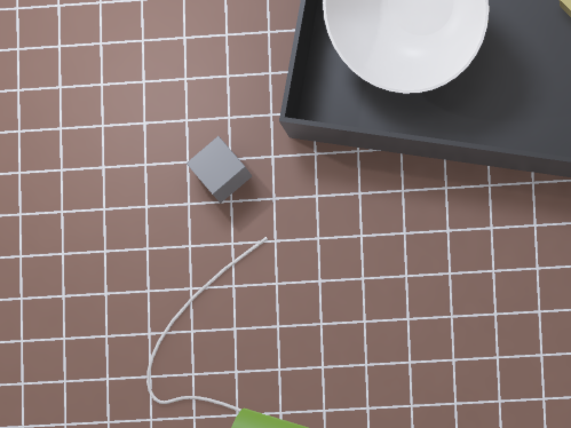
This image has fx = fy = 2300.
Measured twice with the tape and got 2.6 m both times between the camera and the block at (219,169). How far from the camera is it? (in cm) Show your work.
Depth = 260.0 cm (your figure)
No estimate is needed, so the answer is 260.0 cm.
